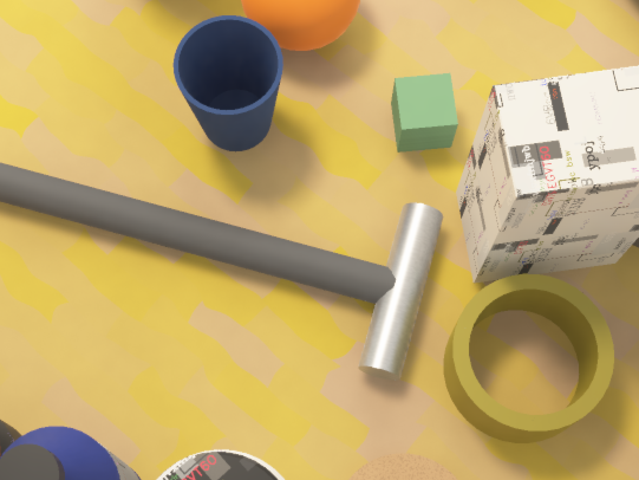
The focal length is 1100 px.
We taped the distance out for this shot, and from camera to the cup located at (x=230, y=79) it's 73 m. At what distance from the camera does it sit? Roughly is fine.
About 73 centimeters, going by the photo. Is 73 m a typo?
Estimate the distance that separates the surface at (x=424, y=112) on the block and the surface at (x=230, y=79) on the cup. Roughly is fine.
13 centimeters
